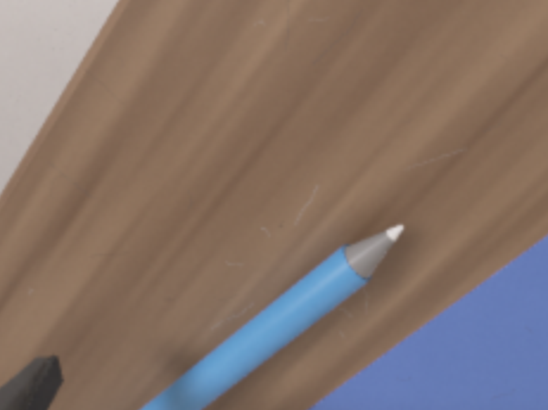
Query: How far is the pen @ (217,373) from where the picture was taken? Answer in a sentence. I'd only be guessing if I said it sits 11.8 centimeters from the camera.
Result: The scene depth at the pen @ (217,373) is 13.5 centimeters.
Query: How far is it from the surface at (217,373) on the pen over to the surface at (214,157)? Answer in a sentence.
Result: Measured point to point, the surface at (217,373) on the pen and the surface at (214,157) are 5 centimeters apart.
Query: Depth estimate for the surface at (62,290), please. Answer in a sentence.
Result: The scene depth at the surface at (62,290) is 13.7 centimeters.
